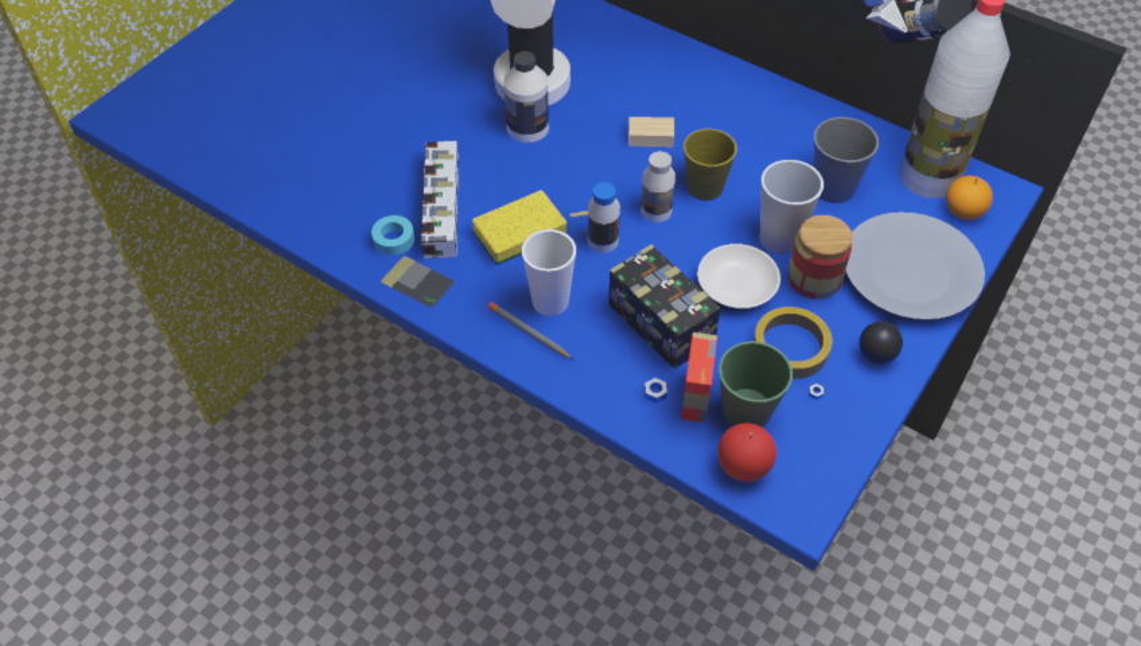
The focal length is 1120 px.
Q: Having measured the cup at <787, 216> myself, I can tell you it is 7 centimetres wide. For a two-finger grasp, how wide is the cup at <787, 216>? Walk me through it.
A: Actual size: about 7.0 cm (your figure)
So the width is 7.0 cm.
